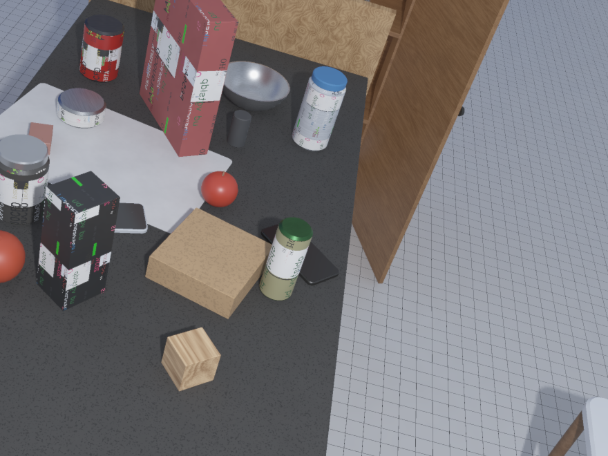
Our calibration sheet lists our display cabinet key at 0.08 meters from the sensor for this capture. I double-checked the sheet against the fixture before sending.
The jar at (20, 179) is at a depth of 1.27 meters.
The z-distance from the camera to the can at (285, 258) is 1.29 meters.
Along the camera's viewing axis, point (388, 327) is 2.54 meters out.
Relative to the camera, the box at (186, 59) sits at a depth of 1.48 meters.
